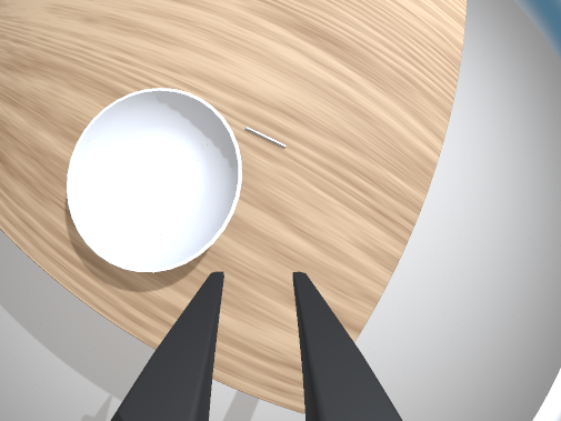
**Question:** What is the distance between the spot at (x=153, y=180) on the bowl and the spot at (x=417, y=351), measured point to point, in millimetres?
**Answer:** roughly 1615 millimetres

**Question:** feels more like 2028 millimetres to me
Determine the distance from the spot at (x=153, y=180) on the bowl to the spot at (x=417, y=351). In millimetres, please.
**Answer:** That's roughly 1615 millimetres.

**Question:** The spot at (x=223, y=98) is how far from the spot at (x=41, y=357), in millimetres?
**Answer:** roughly 1707 millimetres

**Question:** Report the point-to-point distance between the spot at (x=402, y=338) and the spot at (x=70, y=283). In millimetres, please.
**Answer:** approx 1505 millimetres

